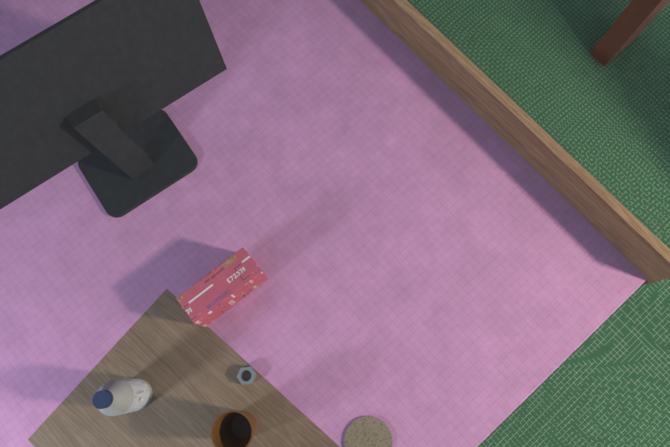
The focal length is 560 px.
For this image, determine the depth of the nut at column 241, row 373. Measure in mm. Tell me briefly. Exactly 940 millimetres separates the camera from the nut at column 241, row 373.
That's given as 940 millimetres.

